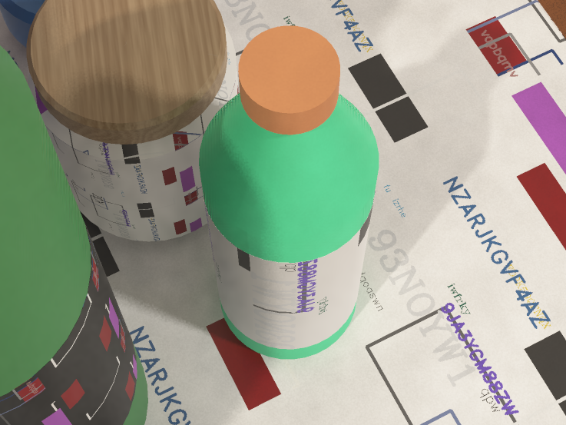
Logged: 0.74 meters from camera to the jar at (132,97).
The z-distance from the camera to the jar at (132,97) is 0.74 meters.
